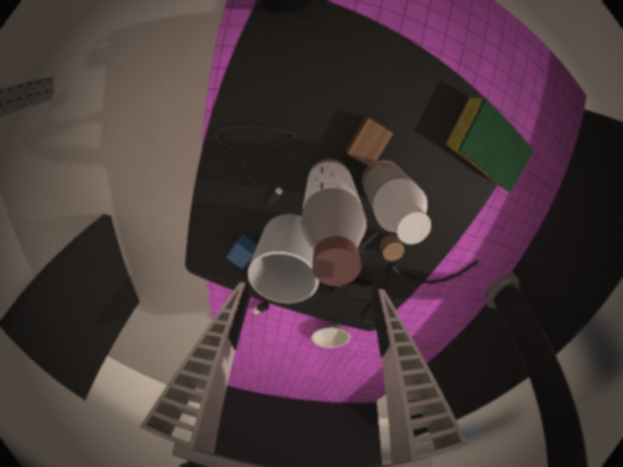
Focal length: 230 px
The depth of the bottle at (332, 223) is 15.2 centimeters.
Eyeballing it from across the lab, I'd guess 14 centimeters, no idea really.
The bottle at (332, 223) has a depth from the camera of 15.2 centimeters.
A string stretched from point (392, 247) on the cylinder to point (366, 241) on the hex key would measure 3.7 centimeters.
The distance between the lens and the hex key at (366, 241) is 31.6 centimeters.
